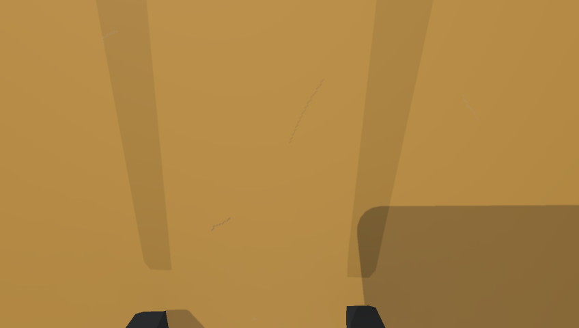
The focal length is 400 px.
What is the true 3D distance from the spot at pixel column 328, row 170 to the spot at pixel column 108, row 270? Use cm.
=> 6.1 centimetres
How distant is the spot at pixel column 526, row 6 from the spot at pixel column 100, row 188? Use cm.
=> 9.7 centimetres
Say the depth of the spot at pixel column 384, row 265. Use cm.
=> 9.7 centimetres
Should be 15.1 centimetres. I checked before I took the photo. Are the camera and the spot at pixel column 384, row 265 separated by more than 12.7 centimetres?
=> yes
